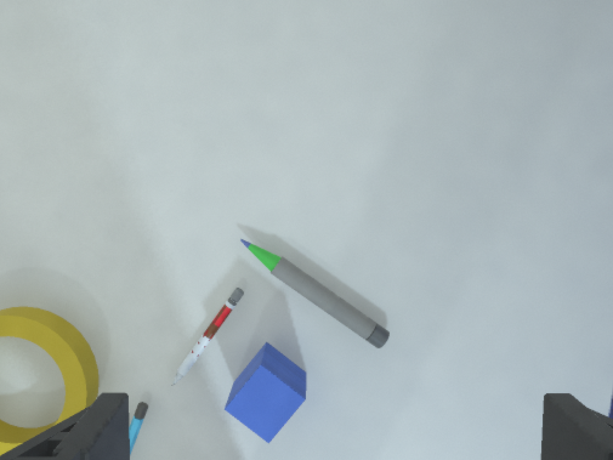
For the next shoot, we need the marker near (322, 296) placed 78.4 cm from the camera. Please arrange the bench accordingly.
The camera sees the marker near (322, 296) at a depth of 41.2 cm.
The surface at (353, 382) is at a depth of 43.4 cm.
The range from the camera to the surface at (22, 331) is 40.7 cm.
